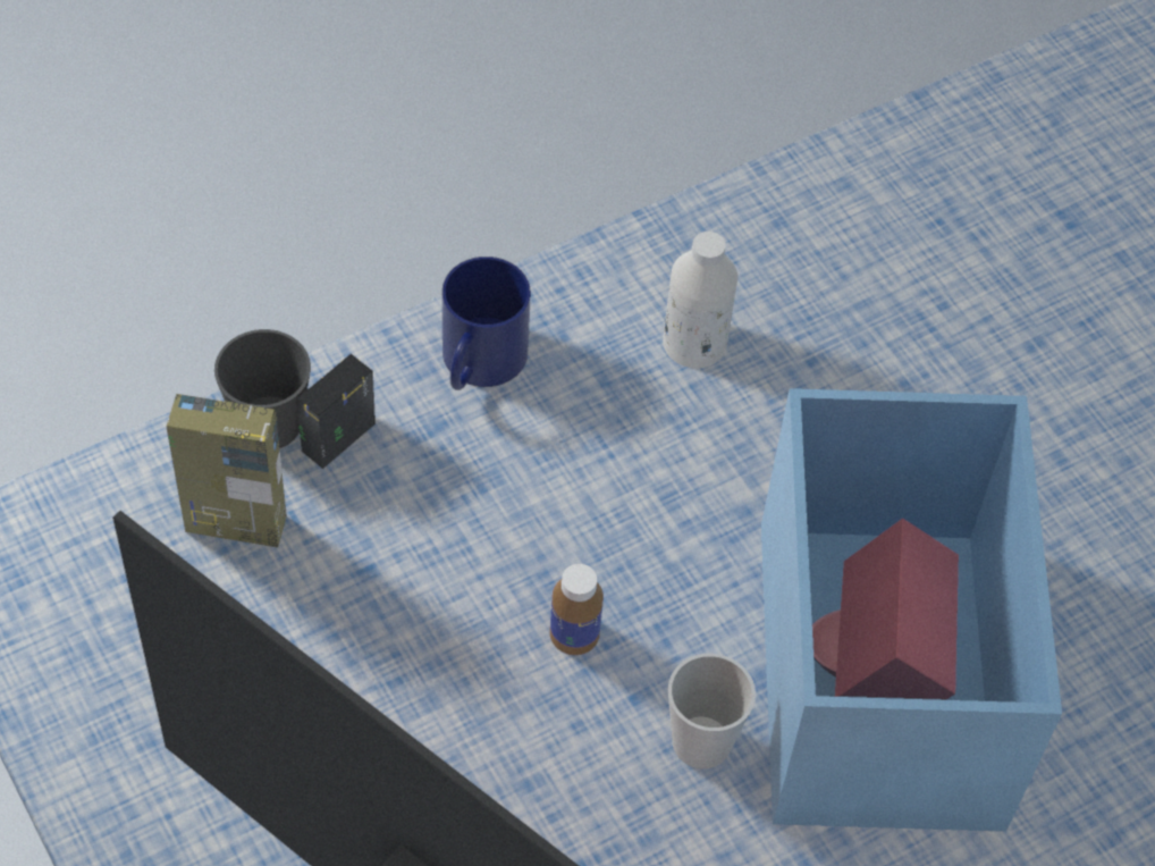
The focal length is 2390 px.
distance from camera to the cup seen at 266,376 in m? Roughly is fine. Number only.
2.2
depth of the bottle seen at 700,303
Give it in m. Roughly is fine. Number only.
2.2
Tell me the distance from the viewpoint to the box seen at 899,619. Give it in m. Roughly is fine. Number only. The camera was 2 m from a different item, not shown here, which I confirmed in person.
2
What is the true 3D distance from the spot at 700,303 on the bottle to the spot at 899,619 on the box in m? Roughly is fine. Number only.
0.4
